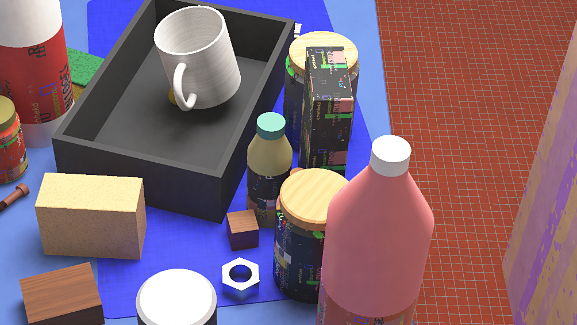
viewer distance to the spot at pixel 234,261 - 102.6 cm
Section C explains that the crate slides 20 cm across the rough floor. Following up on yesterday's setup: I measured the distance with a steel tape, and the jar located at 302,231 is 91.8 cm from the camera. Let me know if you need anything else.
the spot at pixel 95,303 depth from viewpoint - 94.6 cm
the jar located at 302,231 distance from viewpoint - 91.8 cm
